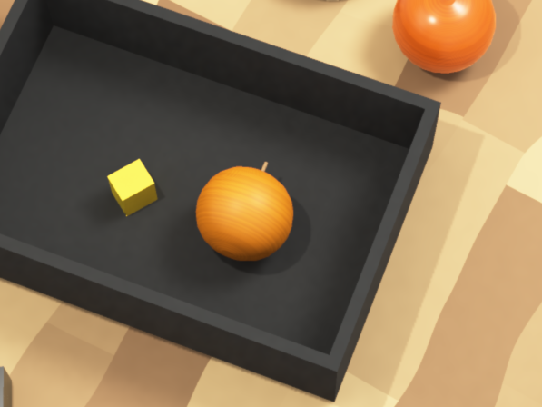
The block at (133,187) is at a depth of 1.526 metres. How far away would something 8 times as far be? 12.208 metres
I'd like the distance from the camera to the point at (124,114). 1.599 metres
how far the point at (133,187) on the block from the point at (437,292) 0.299 metres
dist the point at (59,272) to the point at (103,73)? 0.254 metres
